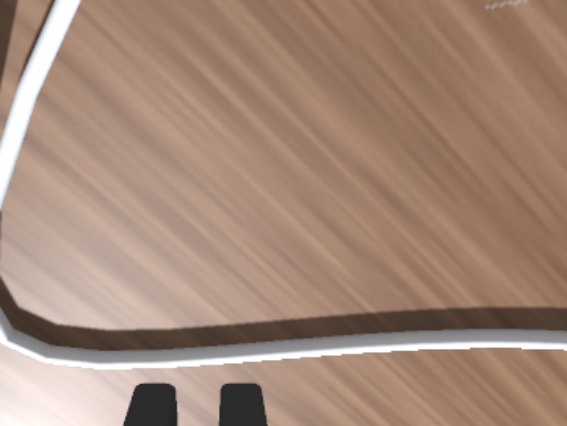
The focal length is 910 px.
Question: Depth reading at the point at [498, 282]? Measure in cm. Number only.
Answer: 21.2

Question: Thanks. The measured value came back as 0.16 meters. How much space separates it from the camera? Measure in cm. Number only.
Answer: 16

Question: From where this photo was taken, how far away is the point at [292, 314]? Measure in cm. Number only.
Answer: 16.5

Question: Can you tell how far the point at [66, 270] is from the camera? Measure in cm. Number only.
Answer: 16.1

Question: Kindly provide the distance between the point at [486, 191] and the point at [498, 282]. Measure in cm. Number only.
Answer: 1.9

